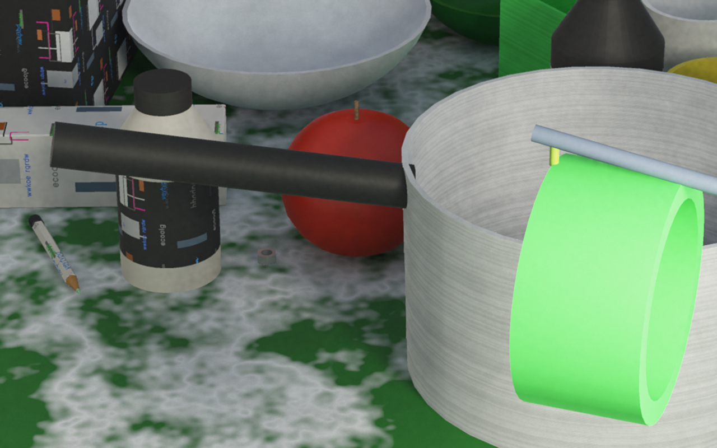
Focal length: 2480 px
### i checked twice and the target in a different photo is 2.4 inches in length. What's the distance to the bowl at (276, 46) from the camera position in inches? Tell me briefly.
Roughly 61.8 inches from the viewpoint.

